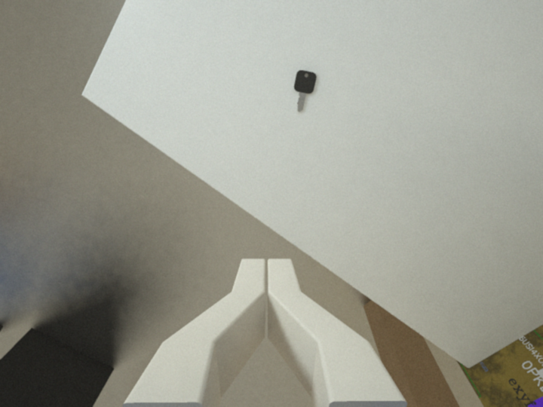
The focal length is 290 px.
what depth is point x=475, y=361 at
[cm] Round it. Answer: 49
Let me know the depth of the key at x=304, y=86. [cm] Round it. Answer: 32
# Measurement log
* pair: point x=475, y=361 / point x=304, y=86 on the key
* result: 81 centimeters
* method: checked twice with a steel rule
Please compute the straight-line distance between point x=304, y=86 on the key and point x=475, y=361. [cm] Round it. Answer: 81
